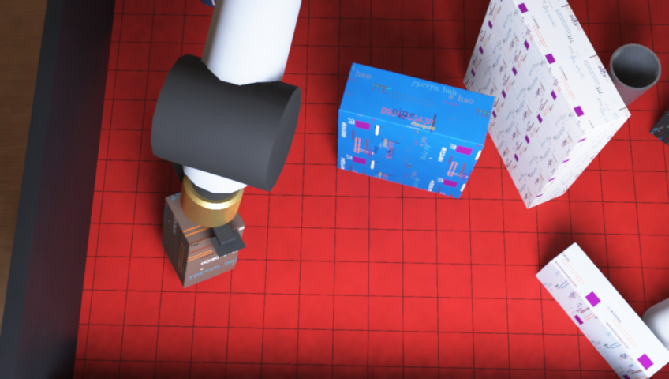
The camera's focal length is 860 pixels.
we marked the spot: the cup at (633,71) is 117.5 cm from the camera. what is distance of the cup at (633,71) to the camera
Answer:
117.5 cm.
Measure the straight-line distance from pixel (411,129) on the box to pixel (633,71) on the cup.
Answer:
About 38.7 cm.
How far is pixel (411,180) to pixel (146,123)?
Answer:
About 37.8 cm.
